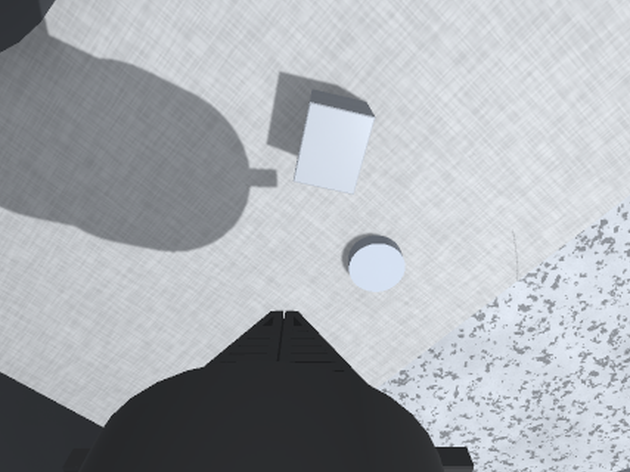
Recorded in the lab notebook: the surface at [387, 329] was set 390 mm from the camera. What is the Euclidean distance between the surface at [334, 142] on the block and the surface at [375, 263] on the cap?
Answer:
123 mm
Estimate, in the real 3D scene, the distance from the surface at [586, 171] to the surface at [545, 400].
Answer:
244 mm
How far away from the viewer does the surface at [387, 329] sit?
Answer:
390 mm
